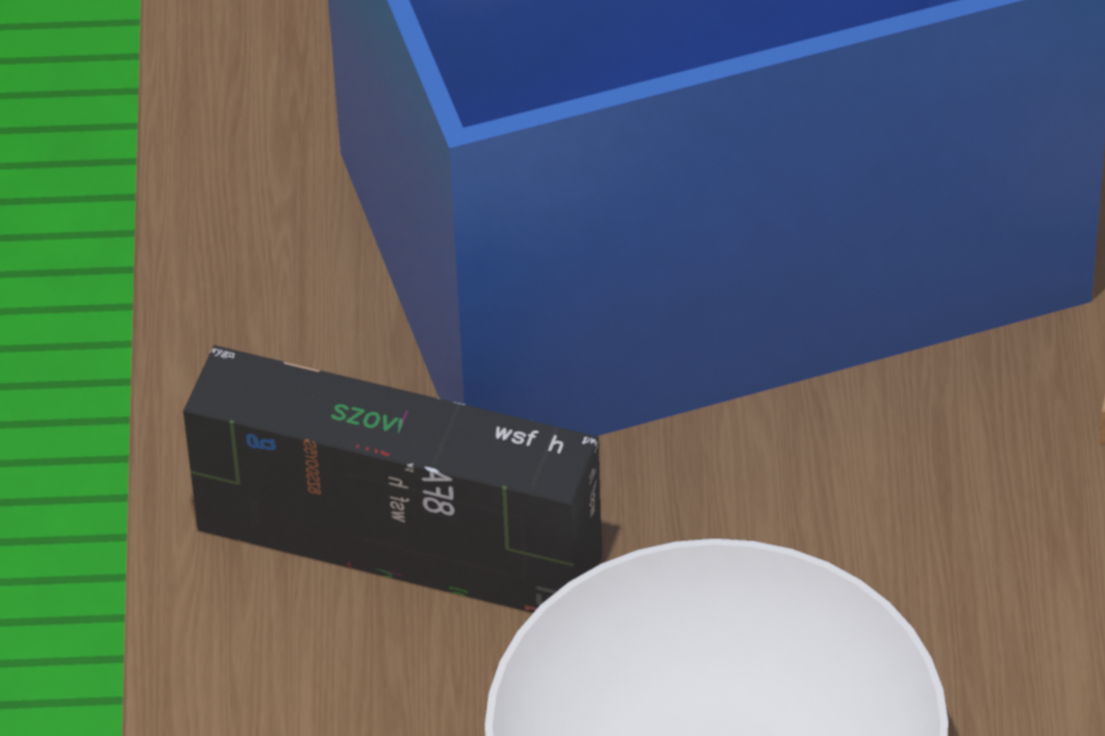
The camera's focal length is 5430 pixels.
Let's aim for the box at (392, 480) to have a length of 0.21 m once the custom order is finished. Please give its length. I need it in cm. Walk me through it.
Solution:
Distance from the camera ≈ 236.2 cm
Endpoints: (185, 433), (601, 533)
Size in the image = √((601 − 185)² + (533 − 433)²) = 428 px
Actual size = distance from the camera × size in the image / focal length = 236.2 × 428 / 5430 = 18.6 cm
